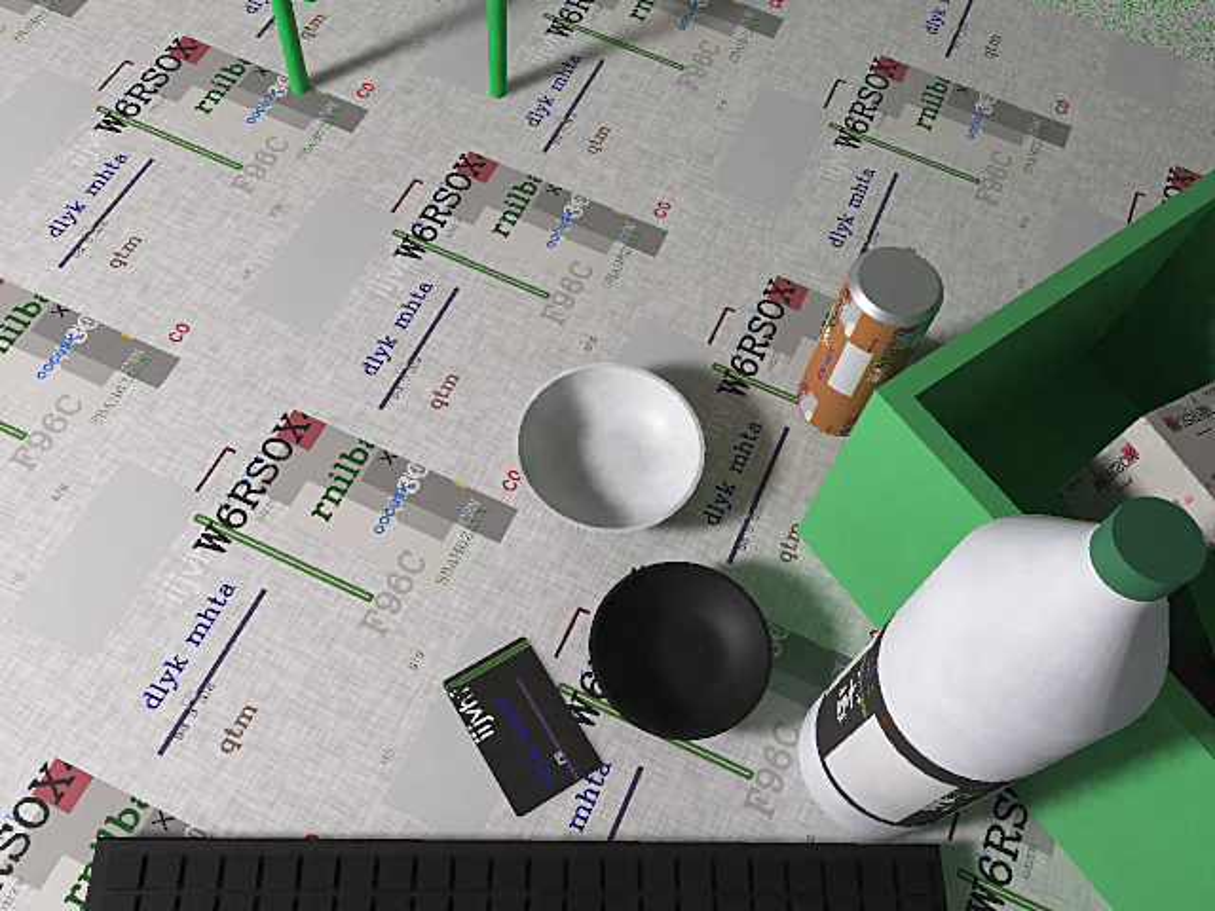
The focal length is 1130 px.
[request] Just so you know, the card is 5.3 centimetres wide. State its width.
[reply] 5.3 centimetres
